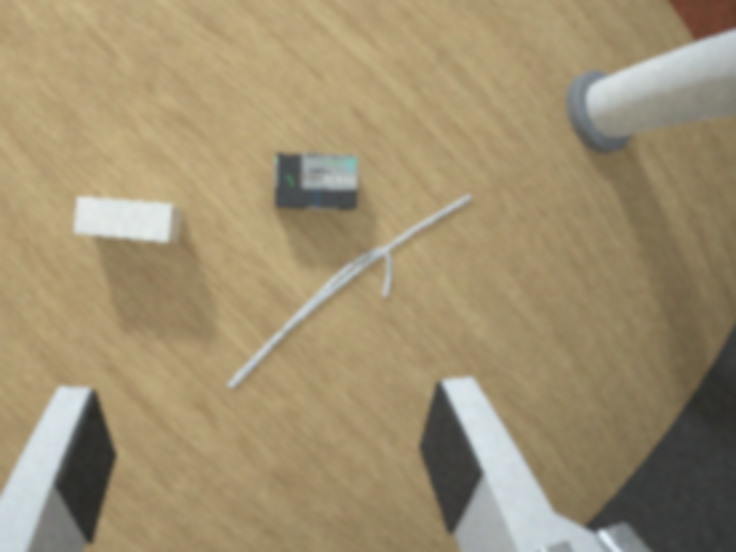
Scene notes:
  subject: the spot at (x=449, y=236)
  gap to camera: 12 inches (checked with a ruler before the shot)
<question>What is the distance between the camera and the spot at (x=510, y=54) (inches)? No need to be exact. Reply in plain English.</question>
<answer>Depth: 12 inches.</answer>
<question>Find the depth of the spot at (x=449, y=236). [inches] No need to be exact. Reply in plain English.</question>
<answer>That's 12 inches.</answer>
